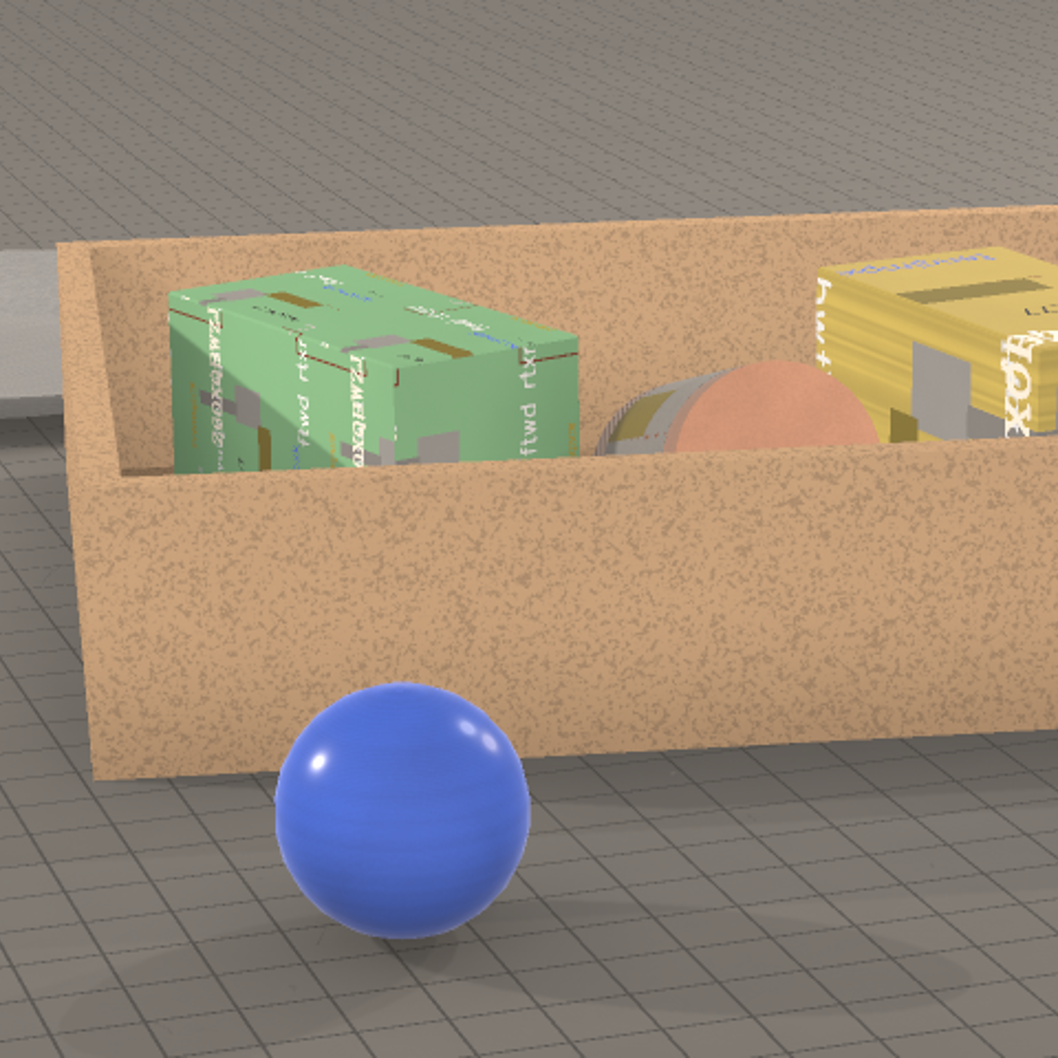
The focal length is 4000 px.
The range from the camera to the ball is 86 centimeters.
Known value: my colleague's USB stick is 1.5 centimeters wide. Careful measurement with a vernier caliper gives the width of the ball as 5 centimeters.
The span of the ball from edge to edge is 5 centimeters.
